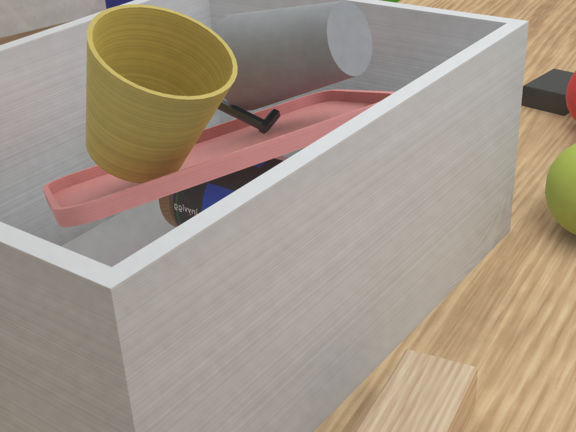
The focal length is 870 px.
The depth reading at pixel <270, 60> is 57.2 cm.
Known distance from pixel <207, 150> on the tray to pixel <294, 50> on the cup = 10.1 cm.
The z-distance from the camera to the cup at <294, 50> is 56.1 cm.
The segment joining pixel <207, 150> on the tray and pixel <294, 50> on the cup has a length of 10.1 cm.
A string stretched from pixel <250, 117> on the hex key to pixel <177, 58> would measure 8 cm.
